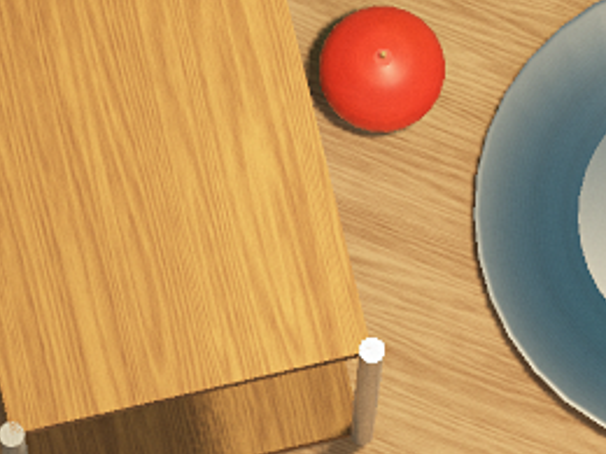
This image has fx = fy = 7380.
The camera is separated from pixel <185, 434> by 3.71 m.
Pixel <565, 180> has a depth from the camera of 3.74 m.
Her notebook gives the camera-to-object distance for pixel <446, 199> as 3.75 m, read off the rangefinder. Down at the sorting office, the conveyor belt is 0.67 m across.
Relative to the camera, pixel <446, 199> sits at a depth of 3.75 m.
